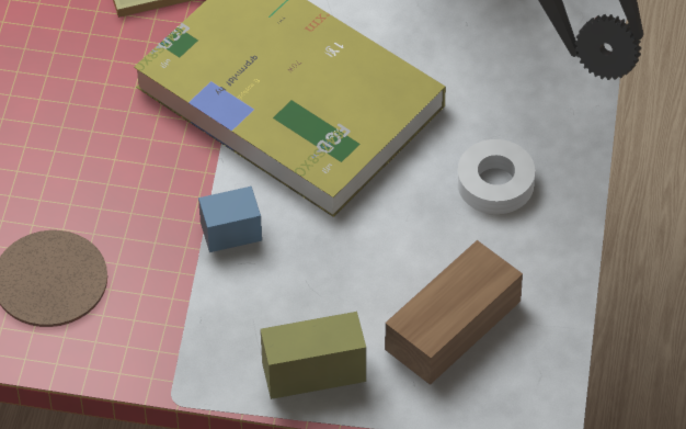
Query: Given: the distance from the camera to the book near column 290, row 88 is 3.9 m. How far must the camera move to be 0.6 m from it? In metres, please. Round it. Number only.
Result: 3.3
